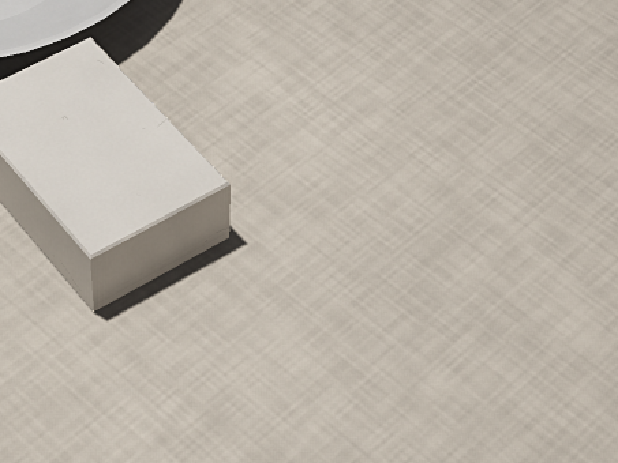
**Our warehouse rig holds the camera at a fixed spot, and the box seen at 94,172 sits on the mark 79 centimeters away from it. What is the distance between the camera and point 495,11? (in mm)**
919 millimetres.

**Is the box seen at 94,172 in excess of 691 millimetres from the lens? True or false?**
True.

